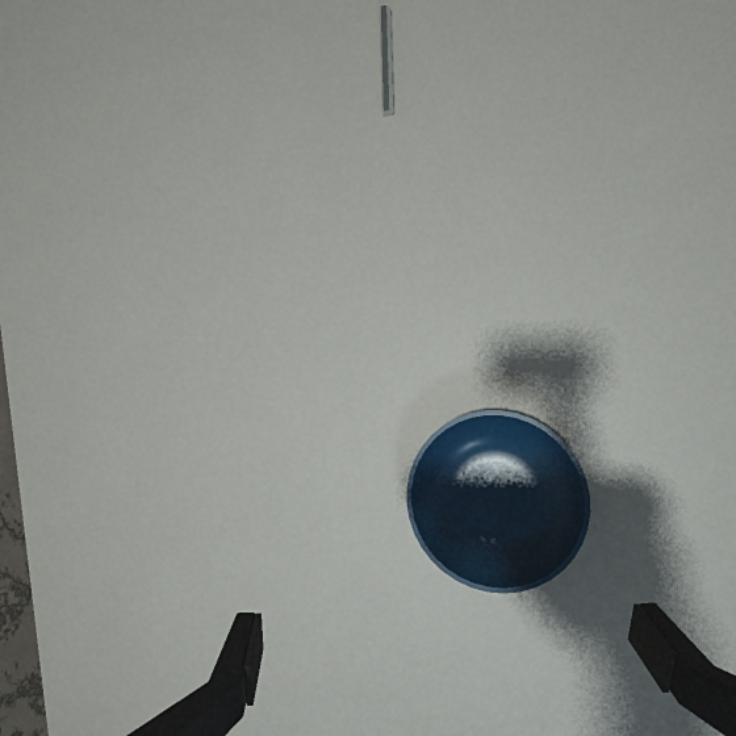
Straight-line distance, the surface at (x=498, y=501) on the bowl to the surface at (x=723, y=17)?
roughly 33.9 cm
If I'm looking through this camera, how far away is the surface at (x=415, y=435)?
roughly 36.5 cm
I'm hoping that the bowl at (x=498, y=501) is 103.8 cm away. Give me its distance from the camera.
roughly 34.3 cm
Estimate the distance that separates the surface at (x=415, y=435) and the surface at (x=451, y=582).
roughly 9.6 cm
